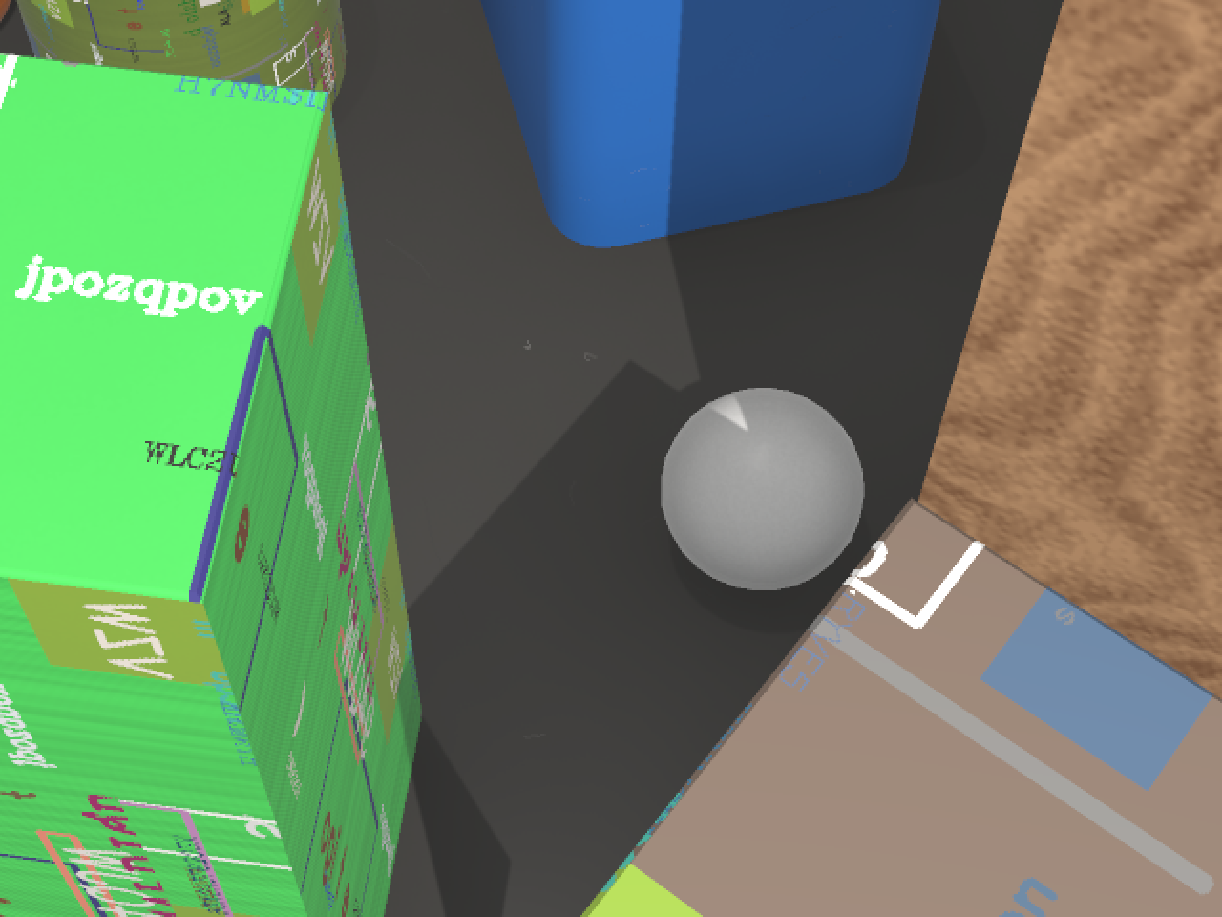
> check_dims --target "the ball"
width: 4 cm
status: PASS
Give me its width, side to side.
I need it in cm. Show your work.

Real span: about 4.0 cm (given)
There's nothing to calculate: the width is 4.0 cm.
